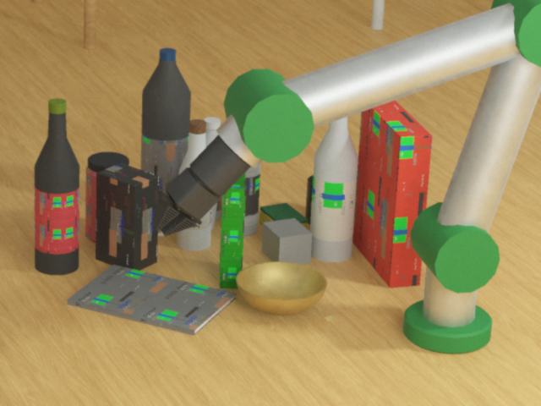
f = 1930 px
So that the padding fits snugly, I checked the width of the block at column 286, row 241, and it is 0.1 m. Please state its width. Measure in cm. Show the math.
Actual span ≈ 10.0 cm, as given
So the width is 10.0 cm.
